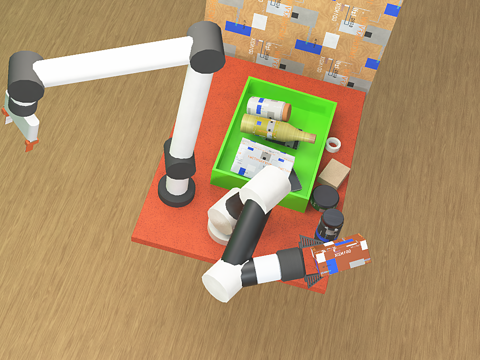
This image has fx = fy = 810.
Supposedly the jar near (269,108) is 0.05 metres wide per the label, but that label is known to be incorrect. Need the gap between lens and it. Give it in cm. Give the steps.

Real size ≈ 5.9 cm
Edge pixels: (267, 117), (271, 99)
Size in the image = √((271 − 267)² + (117 − 99)²) = 18 px
Distance = focal length × real size ÷ size in the image = 810 × 5.9 ÷ 18 = 265.5 cm
